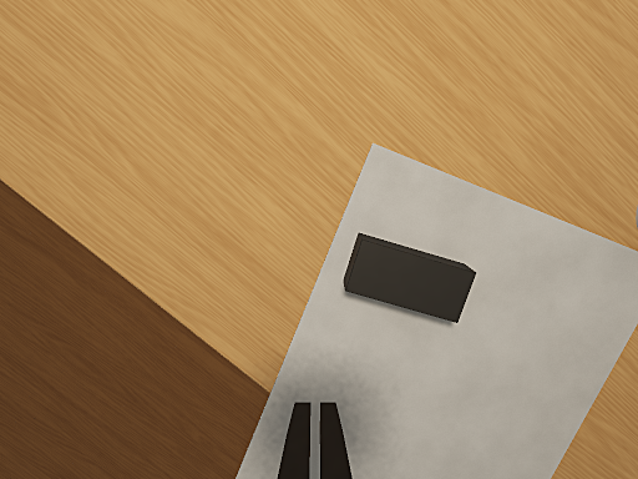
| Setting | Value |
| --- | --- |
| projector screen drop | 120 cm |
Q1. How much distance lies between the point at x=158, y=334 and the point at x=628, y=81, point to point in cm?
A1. 130 cm

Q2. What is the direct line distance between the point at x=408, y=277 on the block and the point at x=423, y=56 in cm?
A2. 16 cm

